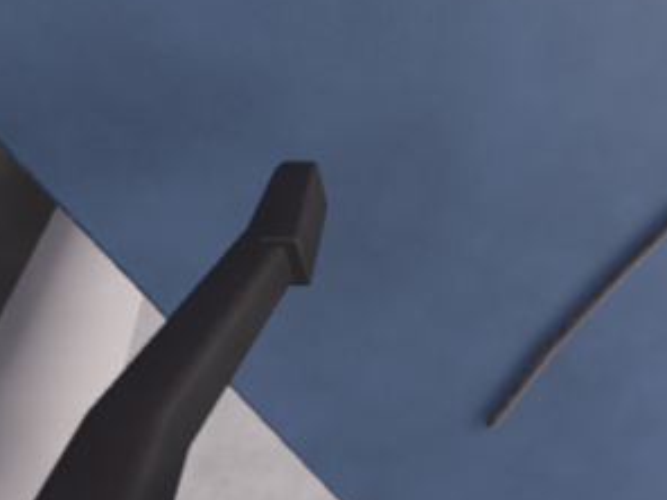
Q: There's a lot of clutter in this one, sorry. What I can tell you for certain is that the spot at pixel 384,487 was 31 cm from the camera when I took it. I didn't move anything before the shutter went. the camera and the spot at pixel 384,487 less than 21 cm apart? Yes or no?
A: No
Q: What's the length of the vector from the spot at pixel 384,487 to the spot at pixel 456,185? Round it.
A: I get 13 cm.
